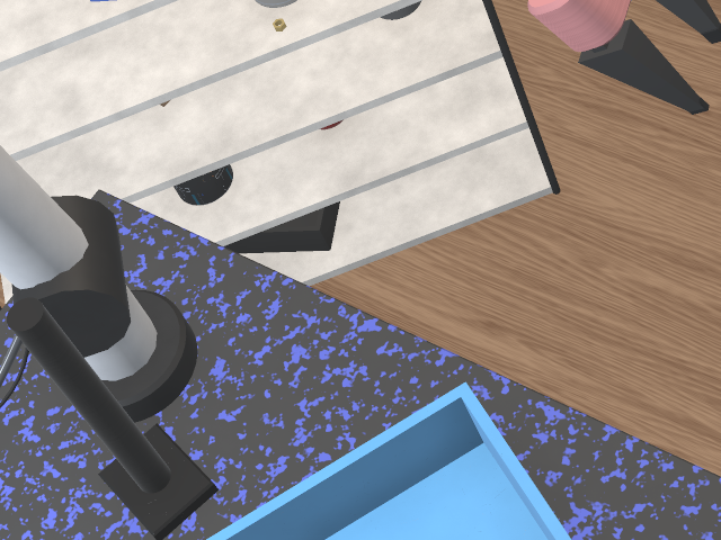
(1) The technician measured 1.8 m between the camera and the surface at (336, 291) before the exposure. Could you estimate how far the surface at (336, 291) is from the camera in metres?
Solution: 1.8 m
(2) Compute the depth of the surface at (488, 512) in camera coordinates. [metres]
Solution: 1.1 m
